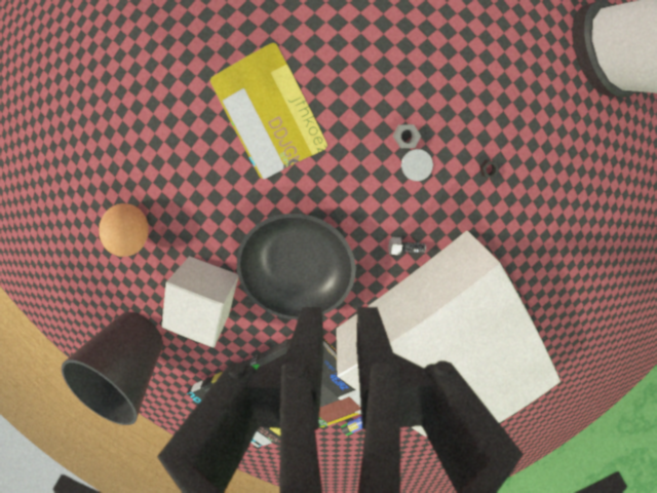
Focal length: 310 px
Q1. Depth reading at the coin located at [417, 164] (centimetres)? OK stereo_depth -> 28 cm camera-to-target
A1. 28 cm

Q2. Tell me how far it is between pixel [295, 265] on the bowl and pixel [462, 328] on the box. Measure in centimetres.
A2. 17.7 cm

